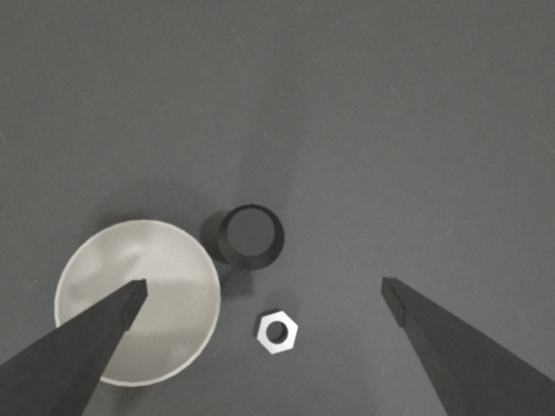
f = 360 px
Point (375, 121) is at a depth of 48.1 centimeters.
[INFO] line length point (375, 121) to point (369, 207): 11.9 centimeters
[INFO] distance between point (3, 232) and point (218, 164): 26.6 centimeters
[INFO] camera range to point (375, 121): 48.1 centimeters
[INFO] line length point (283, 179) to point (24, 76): 35.8 centimeters
